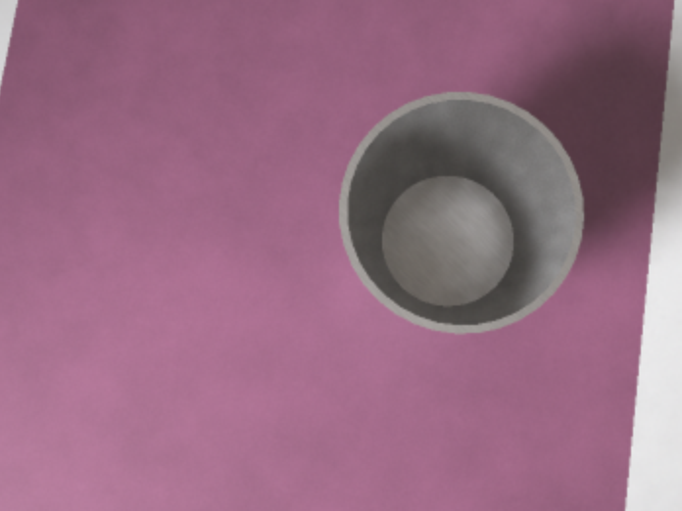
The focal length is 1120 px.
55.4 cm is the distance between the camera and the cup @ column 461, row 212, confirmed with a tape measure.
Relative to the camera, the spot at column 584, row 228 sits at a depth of 55.6 cm.
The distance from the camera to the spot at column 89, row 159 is 56.6 cm.
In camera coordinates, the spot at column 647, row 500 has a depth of 53.8 cm.
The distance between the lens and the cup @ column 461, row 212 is 55.4 cm.
